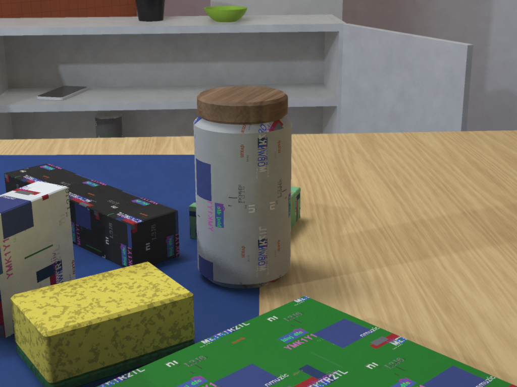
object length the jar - 14.5 cm
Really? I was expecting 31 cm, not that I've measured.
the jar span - 14.5 cm
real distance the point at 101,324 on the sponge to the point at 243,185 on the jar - 14.6 cm
